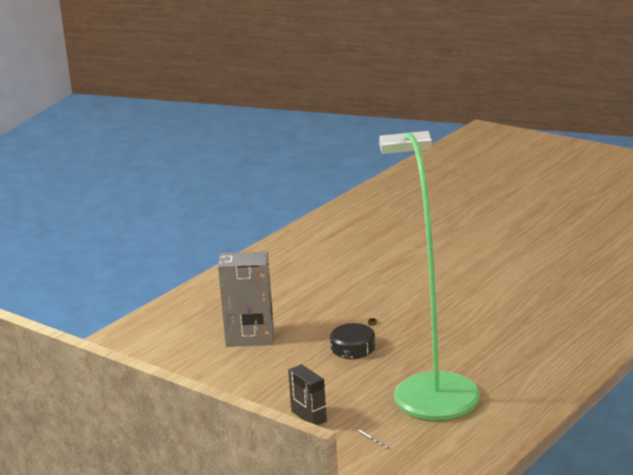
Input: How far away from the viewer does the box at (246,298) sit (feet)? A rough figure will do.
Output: Approximately 8 feet.
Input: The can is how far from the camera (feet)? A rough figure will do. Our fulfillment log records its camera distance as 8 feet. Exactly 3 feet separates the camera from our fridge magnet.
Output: 8 feet.
